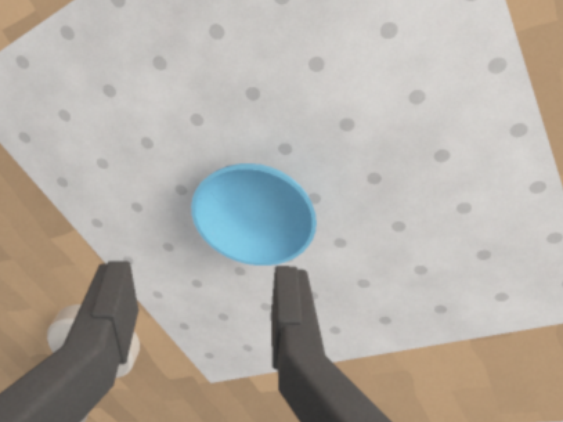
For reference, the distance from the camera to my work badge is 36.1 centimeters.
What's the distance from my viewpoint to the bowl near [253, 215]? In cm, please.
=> 35.4
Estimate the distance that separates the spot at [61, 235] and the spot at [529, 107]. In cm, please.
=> 36
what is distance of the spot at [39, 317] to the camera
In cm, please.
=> 48.2
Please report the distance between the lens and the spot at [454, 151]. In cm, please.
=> 30.6
